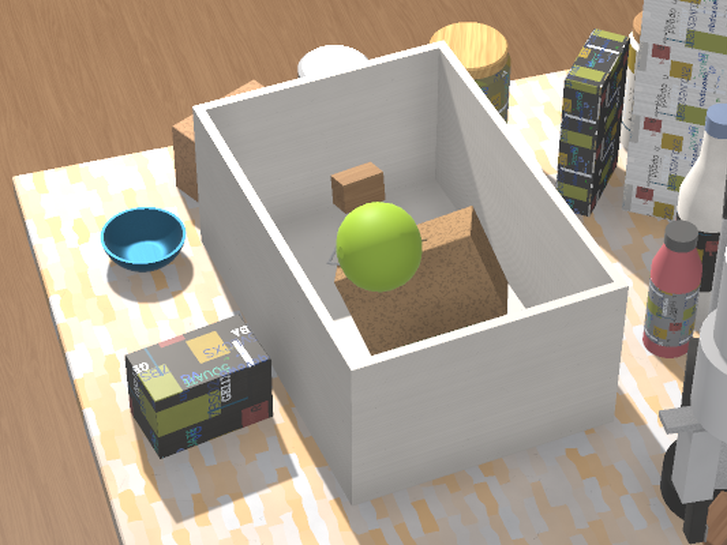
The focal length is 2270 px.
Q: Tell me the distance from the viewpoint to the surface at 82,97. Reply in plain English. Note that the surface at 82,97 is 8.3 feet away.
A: 8.3 feet from the camera.
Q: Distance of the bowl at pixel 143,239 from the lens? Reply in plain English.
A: The depth is 5.4 feet.
